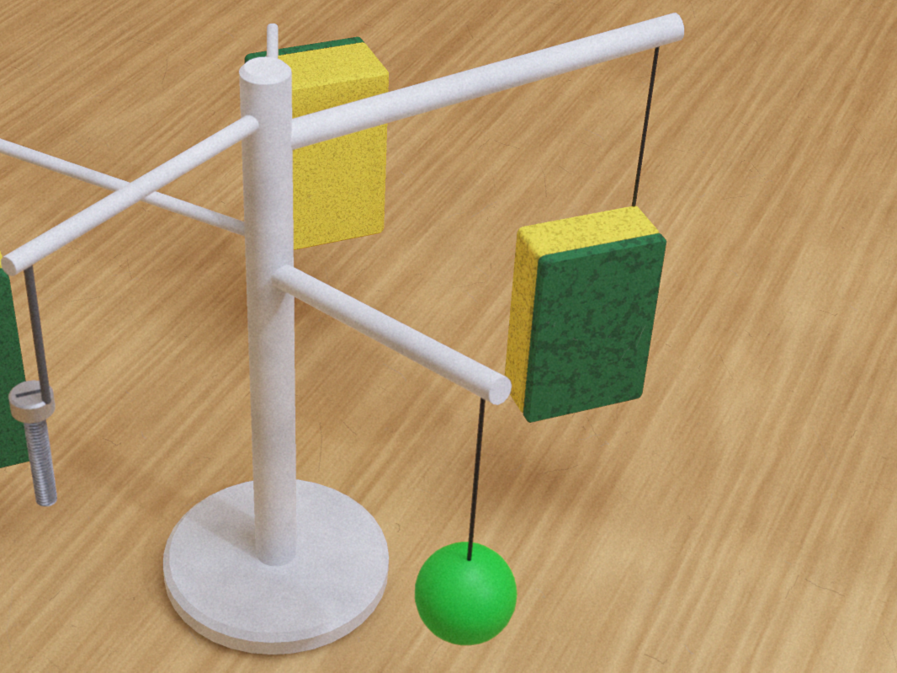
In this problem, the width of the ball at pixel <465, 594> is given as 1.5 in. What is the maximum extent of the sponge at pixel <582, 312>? About 3.6 in.
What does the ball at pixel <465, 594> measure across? 1.5 in.
